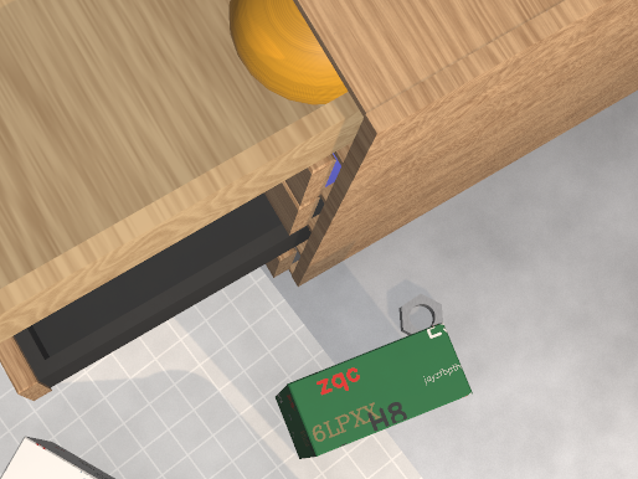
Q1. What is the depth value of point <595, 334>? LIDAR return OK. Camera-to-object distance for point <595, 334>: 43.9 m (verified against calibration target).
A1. That 43.9 m doesn't fit this picture. I'd estimate 43.9 inches.

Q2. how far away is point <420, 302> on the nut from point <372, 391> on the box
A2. 6.8 inches

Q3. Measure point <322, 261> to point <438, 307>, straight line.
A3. 4.5 inches

